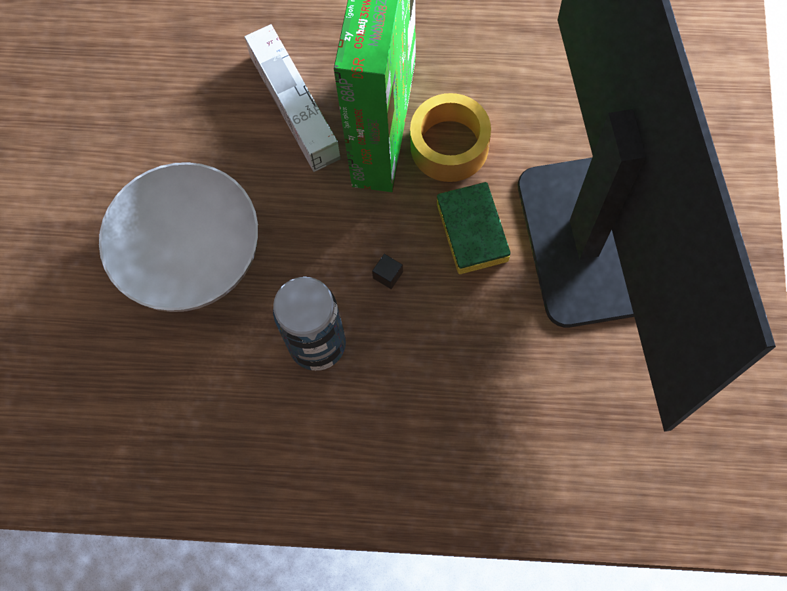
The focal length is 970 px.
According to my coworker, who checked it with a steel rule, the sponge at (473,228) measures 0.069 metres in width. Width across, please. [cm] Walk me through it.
Real size = 6.9 cm (given)
So the width is 6.9 cm.
